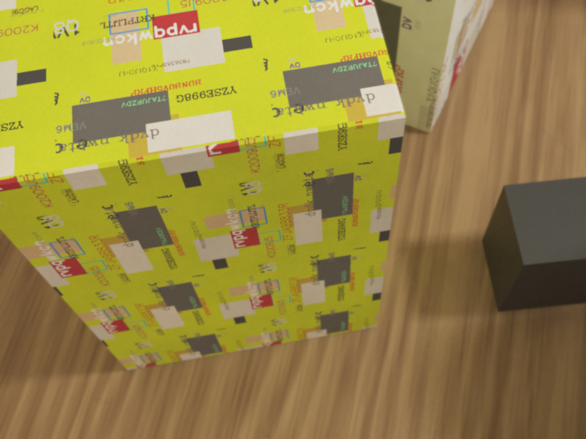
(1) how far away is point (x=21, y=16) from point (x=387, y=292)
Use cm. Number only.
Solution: 18
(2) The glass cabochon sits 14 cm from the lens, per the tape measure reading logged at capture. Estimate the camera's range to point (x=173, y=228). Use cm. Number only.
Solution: 20
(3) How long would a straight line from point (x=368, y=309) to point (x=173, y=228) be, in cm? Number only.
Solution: 11
